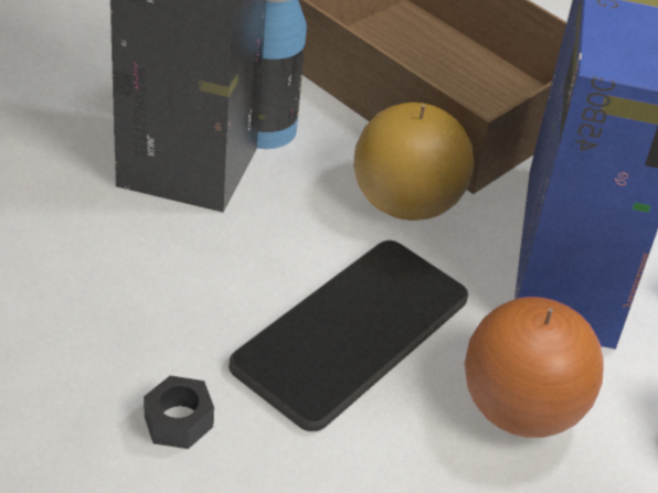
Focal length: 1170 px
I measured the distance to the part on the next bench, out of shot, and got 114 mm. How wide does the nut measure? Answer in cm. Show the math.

Distance ≈ 60.7 cm
Opposite edges: (144, 411), (213, 411)
Size in pixels = 213 - 144 = 69 px
Actual size = distance * size in pixels / focal length = 60.7 * 69 / 1170 = 3.6 cm
